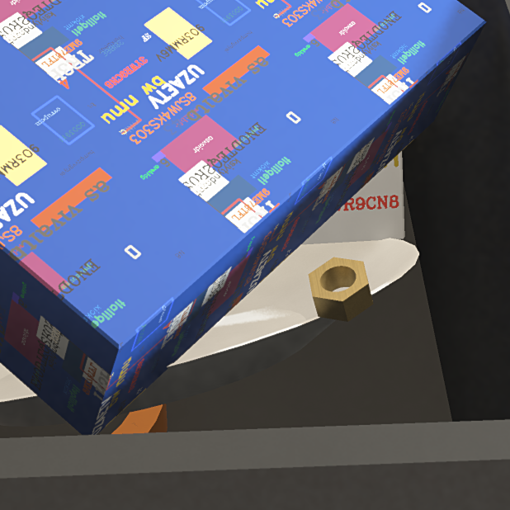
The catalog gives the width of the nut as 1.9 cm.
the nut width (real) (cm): 1.9
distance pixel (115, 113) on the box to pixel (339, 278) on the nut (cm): 9.8
